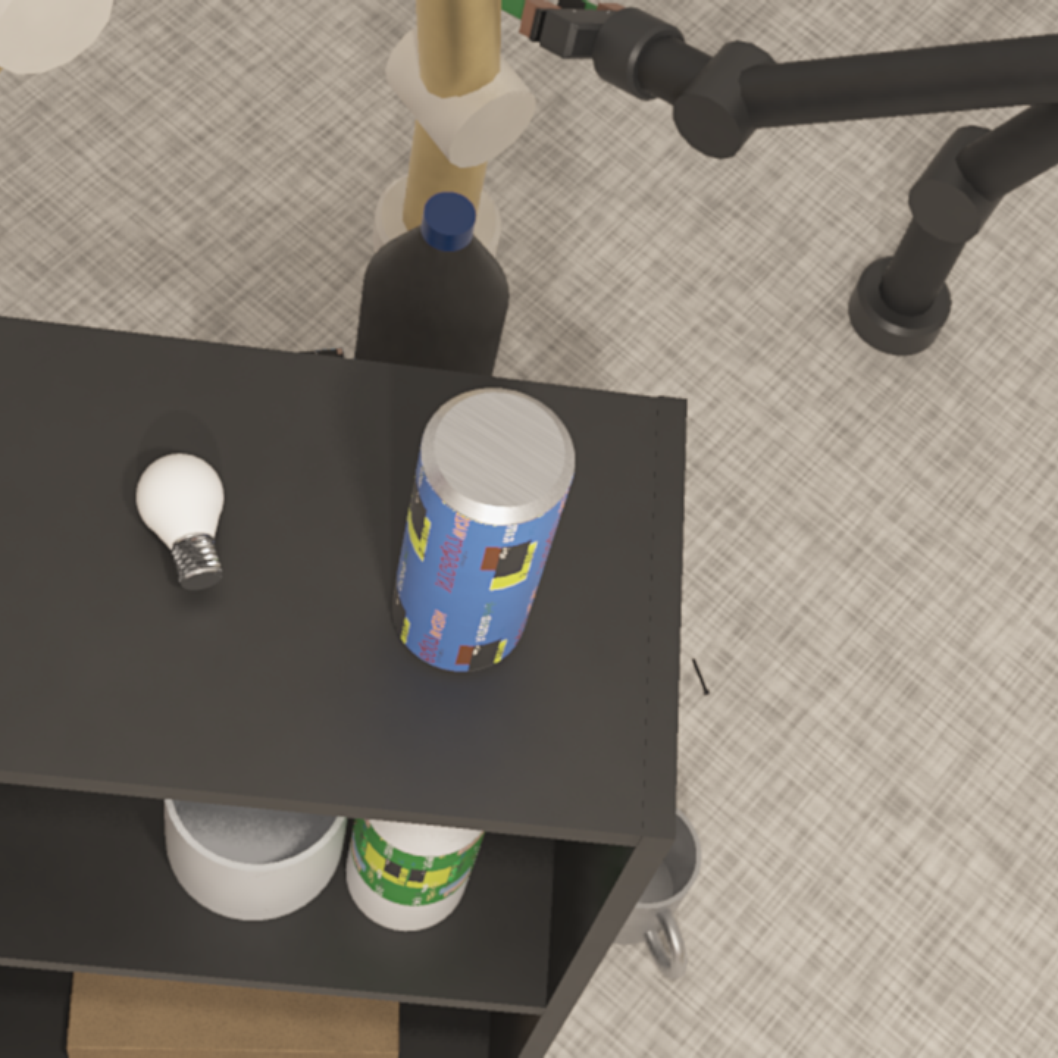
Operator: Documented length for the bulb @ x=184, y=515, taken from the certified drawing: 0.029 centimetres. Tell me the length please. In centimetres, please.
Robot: About 4.8 centimetres, going by the photo. Is 0.029 centimetres a typo?
